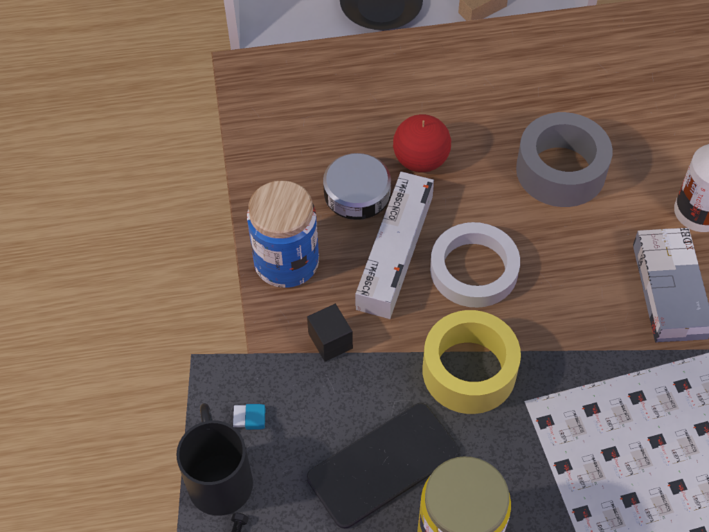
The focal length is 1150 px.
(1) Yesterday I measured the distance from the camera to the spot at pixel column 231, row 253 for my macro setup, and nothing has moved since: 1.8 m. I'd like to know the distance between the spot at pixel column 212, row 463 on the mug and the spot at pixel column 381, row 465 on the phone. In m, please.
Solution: 0.14 m.
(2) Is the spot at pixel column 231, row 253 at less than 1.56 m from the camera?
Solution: No.
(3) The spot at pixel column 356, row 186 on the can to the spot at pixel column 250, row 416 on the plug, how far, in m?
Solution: 0.24 m.
